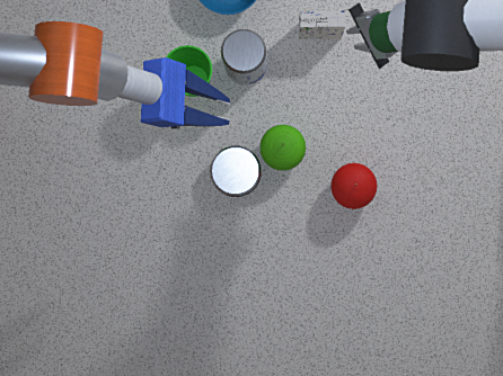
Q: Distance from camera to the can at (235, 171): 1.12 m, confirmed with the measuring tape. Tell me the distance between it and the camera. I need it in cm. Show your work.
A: Depth ≈ 112.0 cm (your figure)
No estimate is needed, so the answer is 112.0 cm.
